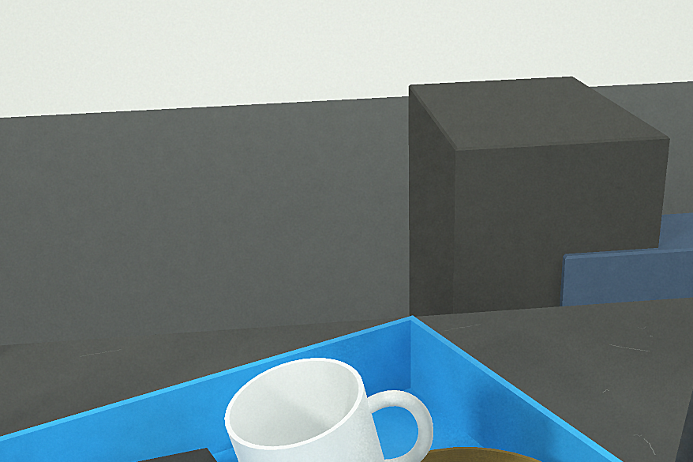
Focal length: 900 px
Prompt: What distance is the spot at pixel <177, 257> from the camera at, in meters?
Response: That's 2.913 m.

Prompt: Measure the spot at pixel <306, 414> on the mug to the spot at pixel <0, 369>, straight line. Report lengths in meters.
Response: ~0.433 m

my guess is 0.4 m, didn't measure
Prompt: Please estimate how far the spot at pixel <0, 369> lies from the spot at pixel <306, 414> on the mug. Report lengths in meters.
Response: It's about 0.433 m.

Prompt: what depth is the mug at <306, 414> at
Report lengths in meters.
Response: I'd say 0.625 m.

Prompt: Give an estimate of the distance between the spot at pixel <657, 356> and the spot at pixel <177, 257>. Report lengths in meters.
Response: Around 2.189 m.

